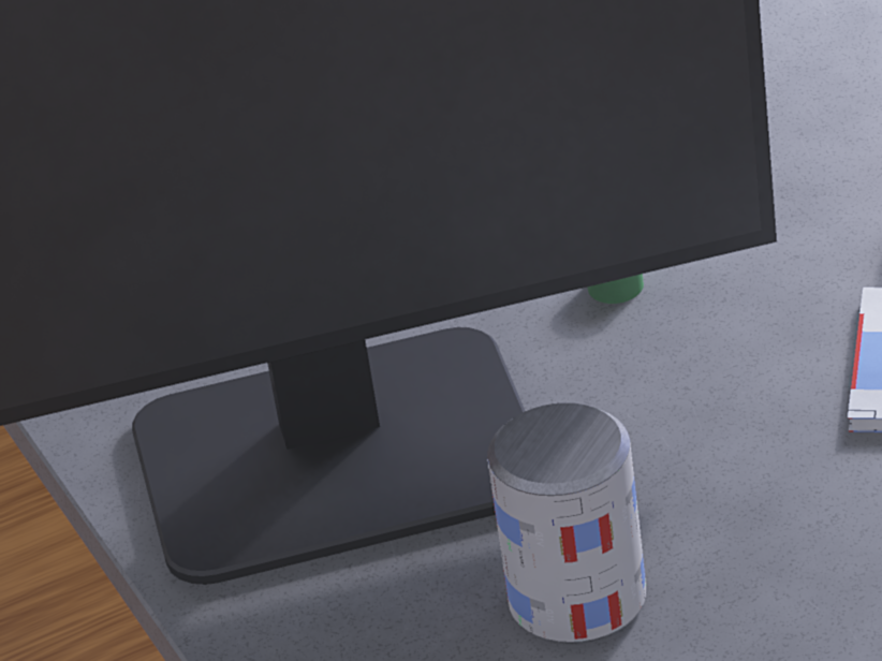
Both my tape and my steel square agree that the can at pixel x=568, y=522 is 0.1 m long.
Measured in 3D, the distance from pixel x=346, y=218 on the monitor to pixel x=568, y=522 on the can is 0.18 m.
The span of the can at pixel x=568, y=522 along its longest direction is 0.1 m.
